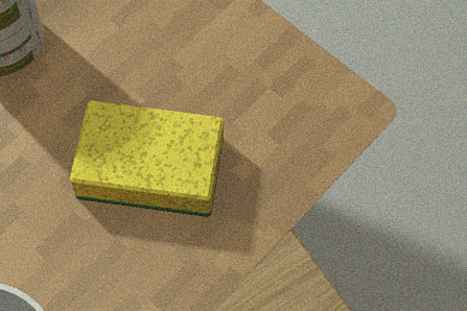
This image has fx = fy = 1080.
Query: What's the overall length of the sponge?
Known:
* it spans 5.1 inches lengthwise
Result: 5.1 inches.
